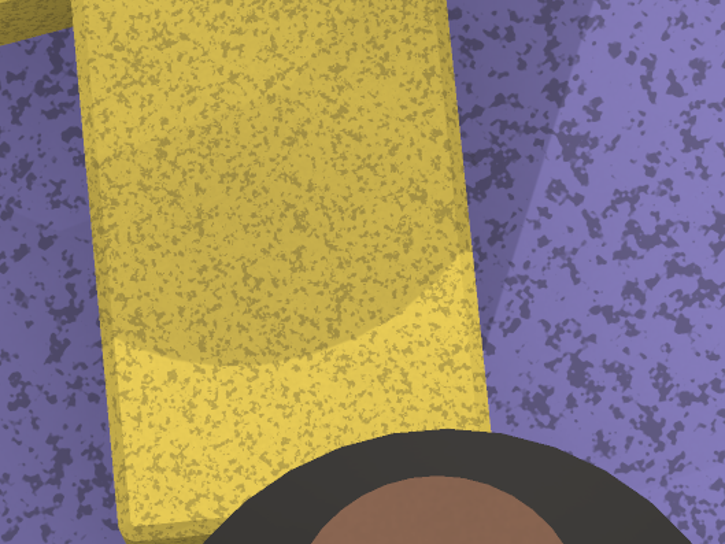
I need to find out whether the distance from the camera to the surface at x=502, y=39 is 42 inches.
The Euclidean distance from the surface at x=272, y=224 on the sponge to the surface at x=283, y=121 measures 0.6 inches.
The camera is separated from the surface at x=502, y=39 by 34.2 inches.
